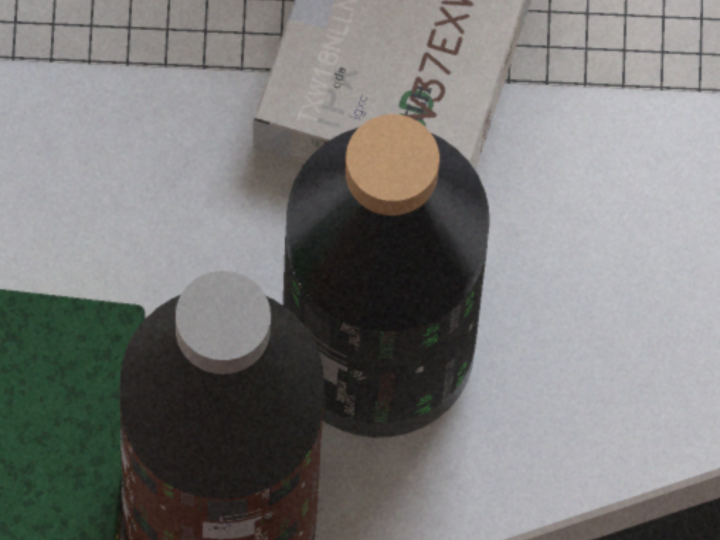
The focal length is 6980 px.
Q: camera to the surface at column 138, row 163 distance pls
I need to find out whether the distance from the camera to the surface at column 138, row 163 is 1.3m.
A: around 2.44m
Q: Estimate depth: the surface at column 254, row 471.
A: around 2.25m
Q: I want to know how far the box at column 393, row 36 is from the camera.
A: around 2.43m
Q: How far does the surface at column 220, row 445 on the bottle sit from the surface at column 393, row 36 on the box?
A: around 0.24m
